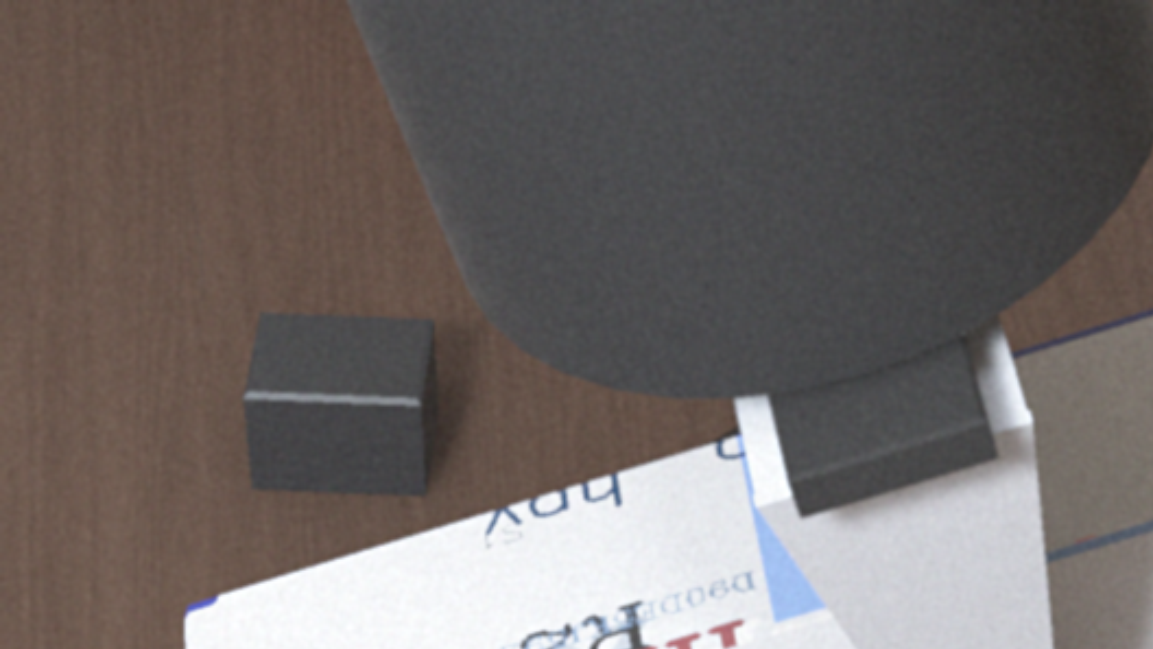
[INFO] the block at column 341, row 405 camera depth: 36.9 inches
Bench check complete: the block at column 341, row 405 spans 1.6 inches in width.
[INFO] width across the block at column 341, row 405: 1.6 inches
